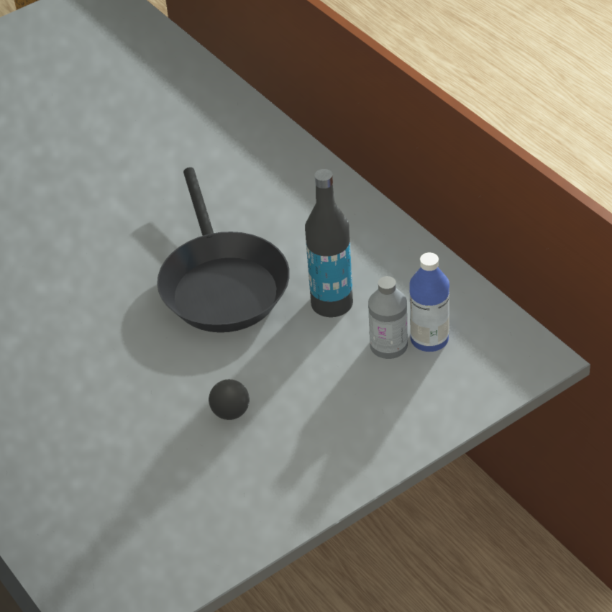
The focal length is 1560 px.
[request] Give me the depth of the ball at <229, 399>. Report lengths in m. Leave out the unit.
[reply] 2.57
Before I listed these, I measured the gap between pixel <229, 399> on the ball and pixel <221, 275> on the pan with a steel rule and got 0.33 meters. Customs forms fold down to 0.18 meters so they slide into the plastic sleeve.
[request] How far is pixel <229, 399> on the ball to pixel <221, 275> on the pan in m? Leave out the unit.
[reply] 0.33
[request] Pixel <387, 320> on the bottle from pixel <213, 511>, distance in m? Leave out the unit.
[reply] 0.4
